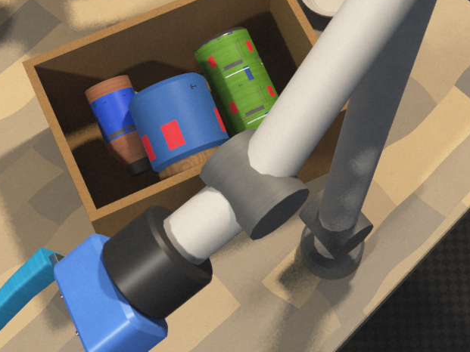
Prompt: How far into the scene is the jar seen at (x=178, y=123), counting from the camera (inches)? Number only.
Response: 46

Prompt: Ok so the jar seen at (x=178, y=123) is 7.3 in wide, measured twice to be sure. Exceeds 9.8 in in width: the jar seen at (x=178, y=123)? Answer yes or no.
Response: No.

